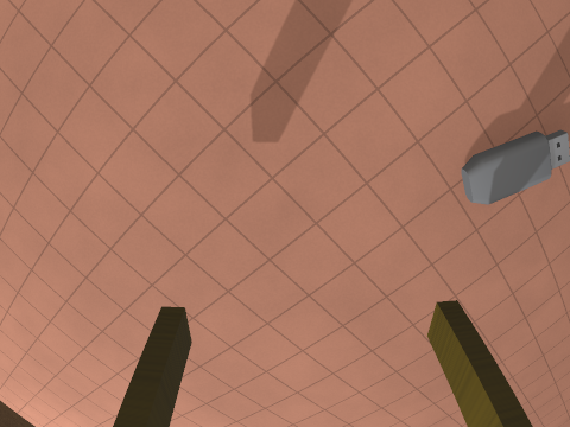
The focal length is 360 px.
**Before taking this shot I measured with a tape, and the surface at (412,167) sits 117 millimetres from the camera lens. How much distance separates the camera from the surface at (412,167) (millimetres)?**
117

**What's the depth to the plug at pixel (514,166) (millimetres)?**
106

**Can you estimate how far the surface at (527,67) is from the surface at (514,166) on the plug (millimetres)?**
37

